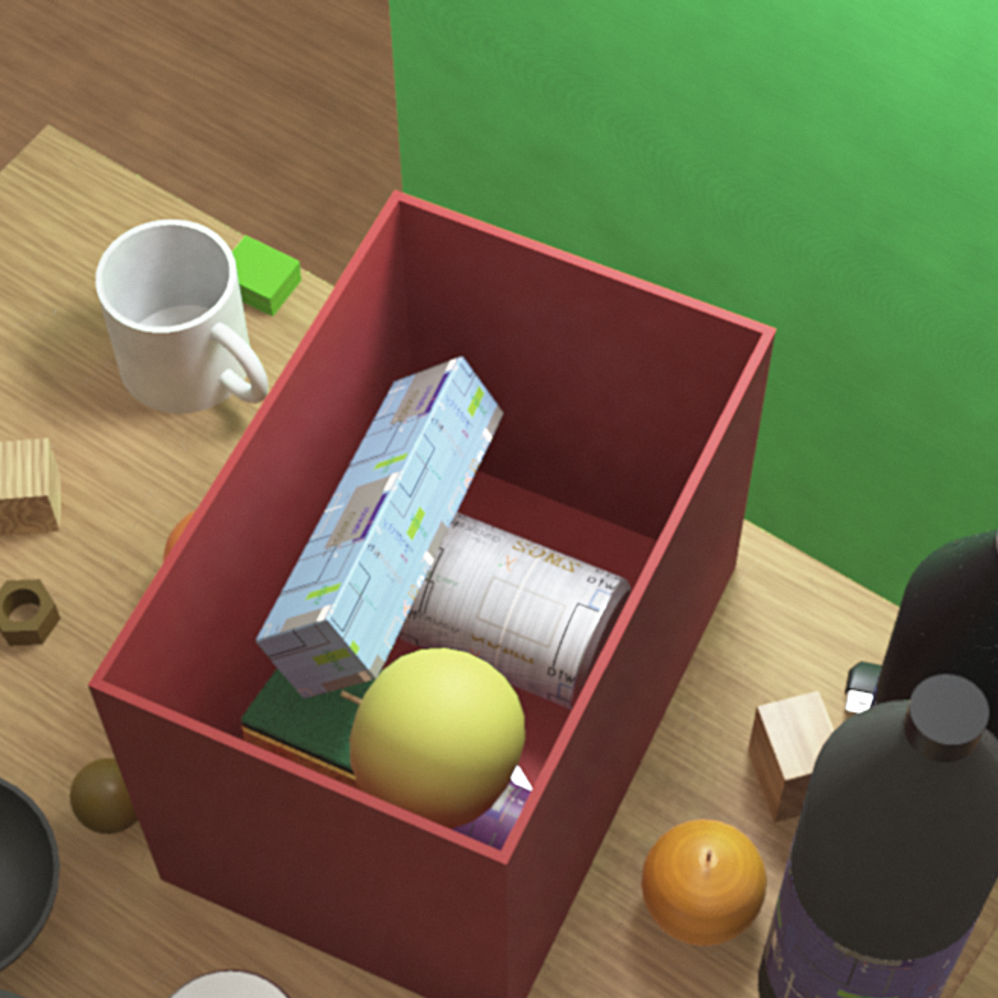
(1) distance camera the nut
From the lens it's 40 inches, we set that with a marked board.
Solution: 40 inches.
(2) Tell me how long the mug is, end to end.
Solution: Roughly 3.6 inches.
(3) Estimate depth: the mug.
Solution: Roughly 42.8 inches.
